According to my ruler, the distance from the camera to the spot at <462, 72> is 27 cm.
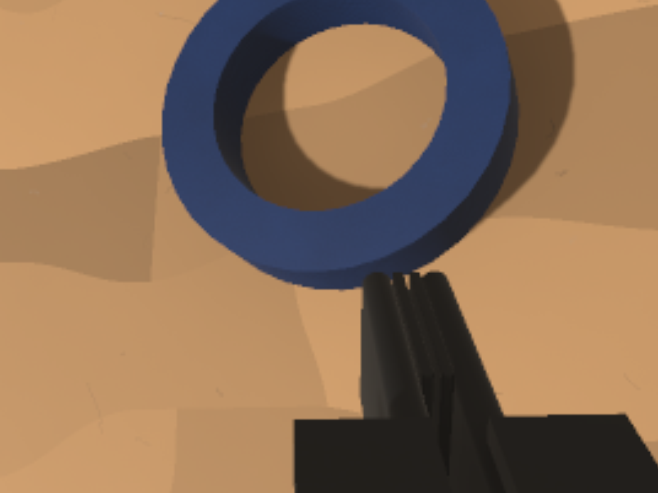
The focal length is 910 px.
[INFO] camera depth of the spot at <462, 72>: 27 cm
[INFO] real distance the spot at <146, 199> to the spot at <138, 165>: 1.4 cm
